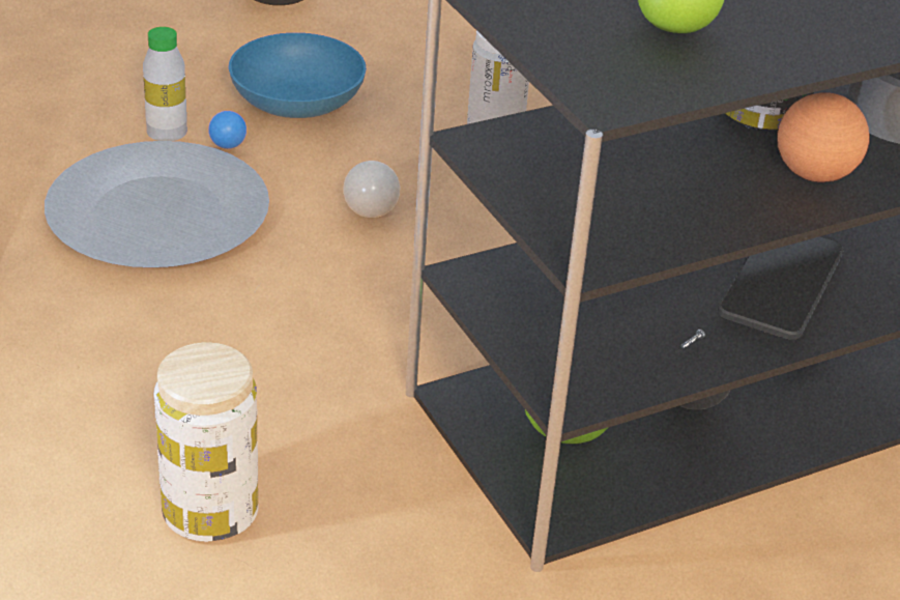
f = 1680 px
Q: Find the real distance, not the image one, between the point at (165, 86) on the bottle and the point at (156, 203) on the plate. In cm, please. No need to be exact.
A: approximately 14 centimetres
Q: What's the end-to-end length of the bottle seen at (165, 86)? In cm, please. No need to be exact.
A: approximately 12 centimetres
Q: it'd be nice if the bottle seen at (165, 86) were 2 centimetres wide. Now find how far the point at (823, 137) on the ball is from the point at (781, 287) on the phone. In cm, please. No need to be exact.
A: approximately 18 centimetres
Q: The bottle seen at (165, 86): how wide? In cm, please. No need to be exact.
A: approximately 4 centimetres
